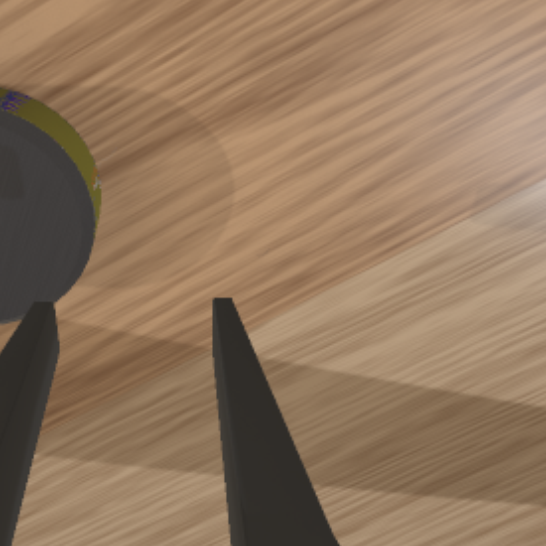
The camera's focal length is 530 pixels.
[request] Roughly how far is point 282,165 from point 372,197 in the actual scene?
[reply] roughly 1.7 inches
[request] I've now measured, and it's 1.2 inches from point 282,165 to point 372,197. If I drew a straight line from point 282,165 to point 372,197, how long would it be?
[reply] It comes to 1.2 inches.
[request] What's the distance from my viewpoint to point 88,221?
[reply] It's 5 inches away.
